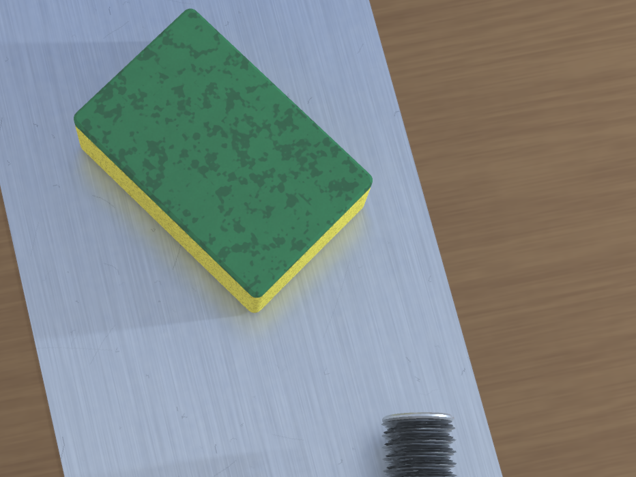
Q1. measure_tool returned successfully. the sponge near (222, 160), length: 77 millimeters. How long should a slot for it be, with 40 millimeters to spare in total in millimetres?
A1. 117 millimeters

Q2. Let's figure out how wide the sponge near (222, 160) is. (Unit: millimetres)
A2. ~52 millimeters

